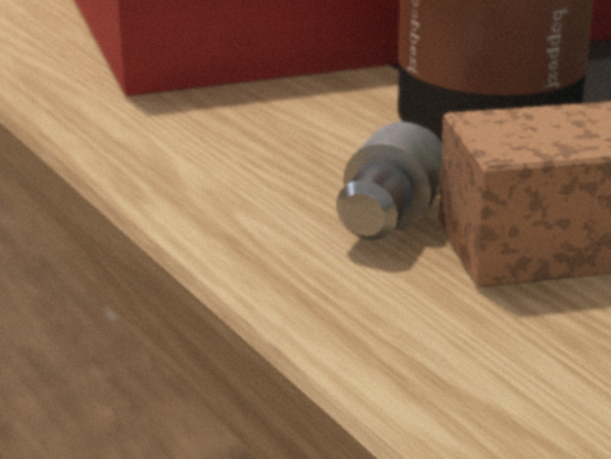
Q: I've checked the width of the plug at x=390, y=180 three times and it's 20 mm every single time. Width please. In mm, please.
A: 20
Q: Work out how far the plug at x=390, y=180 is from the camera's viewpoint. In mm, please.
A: 240
